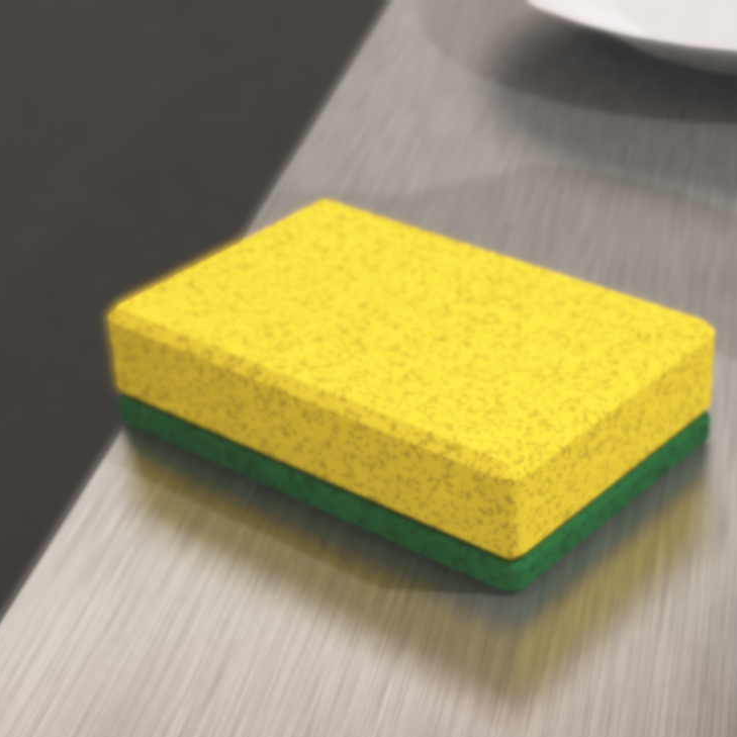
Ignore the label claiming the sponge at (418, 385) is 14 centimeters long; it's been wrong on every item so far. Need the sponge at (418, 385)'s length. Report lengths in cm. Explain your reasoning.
Distance ≈ 33.2 cm
Edges: (123, 301), (663, 474)
Size in pixels = √((663 - 123)² + (474 - 301)²) = 567 px
Focal length ≈ 1820 px
Physical size = distance × size in pixels / focal length = 33.2 × 567 / 1820 = 10.3 cm
